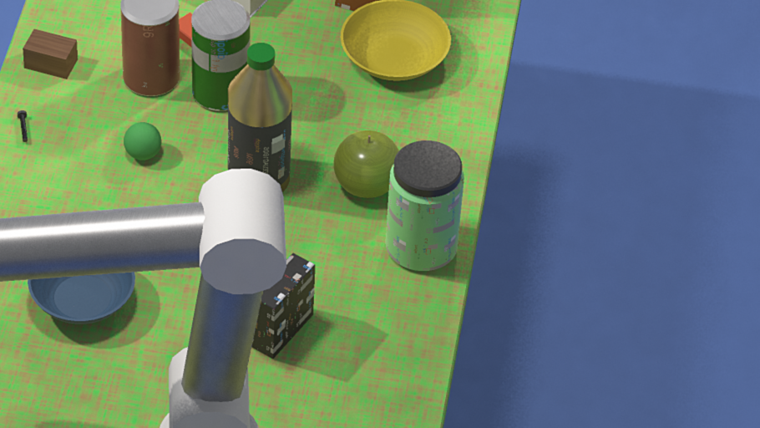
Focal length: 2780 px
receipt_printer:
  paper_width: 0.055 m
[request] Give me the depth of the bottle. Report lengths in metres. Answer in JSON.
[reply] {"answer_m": 2.99}
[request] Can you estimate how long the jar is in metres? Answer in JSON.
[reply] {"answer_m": 0.15}
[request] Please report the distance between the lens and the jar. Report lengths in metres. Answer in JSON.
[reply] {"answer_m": 2.94}
